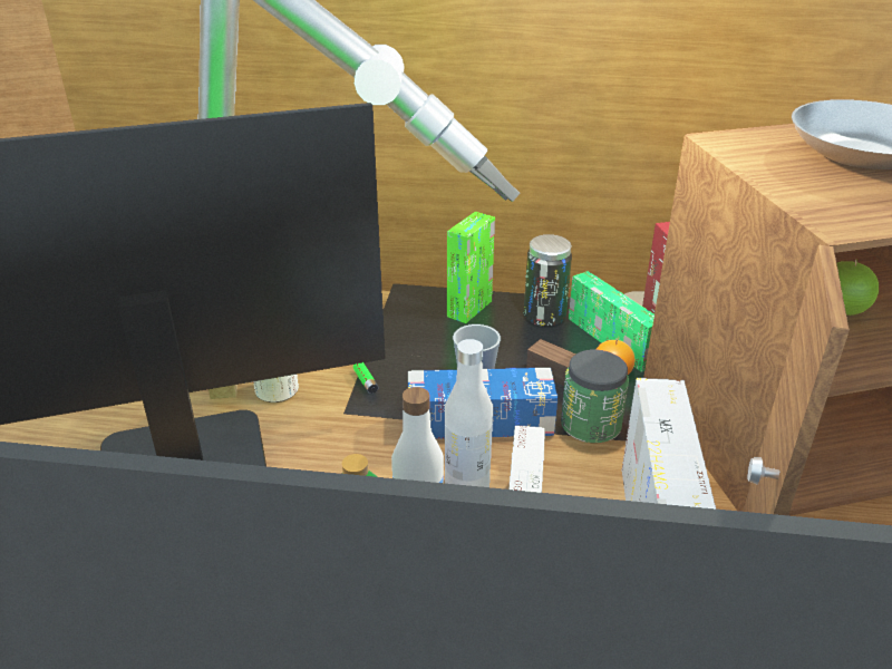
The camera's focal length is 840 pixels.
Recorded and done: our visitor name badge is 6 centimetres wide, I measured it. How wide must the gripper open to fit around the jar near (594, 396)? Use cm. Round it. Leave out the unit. 8
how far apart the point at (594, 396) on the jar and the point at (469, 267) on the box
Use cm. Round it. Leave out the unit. 36
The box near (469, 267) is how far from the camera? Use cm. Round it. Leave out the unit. 140
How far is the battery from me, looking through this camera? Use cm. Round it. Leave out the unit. 130
